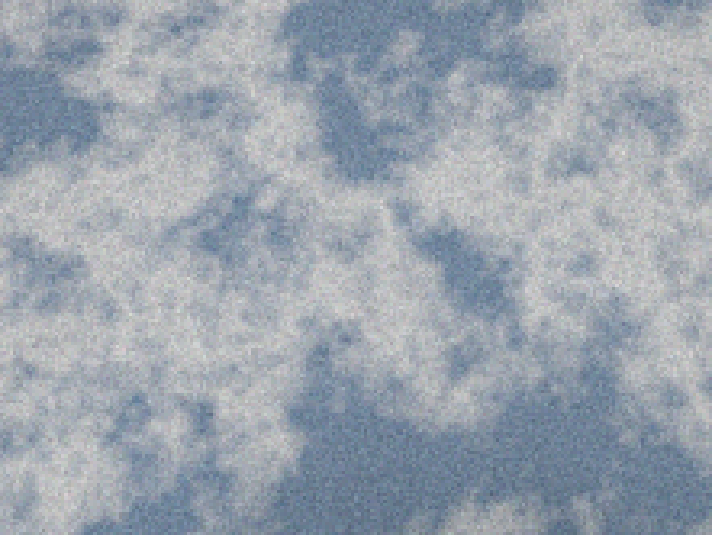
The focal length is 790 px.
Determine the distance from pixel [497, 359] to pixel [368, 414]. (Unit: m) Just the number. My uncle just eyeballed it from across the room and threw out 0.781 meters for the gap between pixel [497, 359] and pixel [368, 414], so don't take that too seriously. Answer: 0.033
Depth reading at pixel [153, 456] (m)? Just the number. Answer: 0.183
